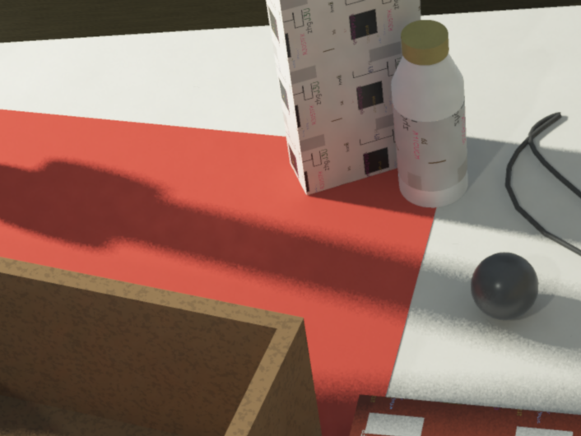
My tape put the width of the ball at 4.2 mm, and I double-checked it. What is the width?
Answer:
I think there's been a mix-up: it looks like 4.2 centimeters, not 4.2 mm.
